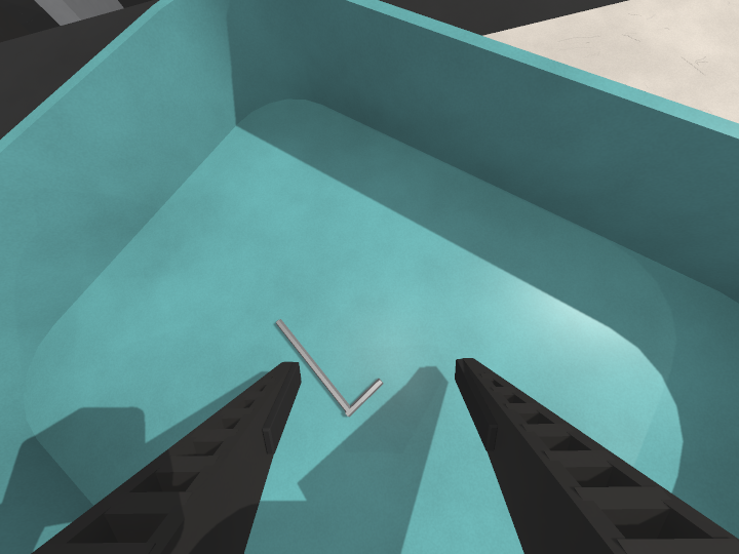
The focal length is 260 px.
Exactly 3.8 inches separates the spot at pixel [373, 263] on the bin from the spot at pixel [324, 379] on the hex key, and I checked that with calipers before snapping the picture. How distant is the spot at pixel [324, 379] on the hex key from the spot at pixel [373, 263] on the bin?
3.8 inches
